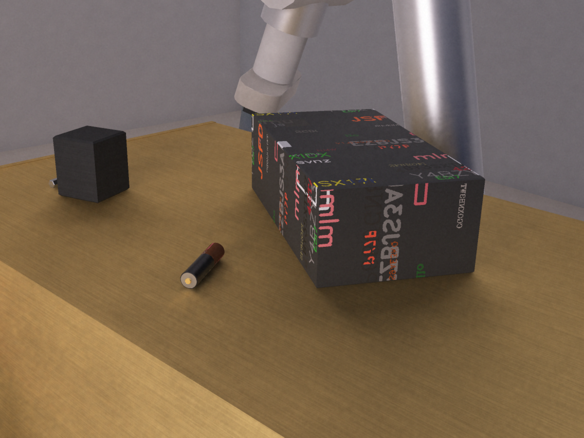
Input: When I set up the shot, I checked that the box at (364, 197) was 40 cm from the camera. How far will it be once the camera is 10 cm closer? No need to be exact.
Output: 30 cm.
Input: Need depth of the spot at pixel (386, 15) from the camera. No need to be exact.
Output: 379 cm.
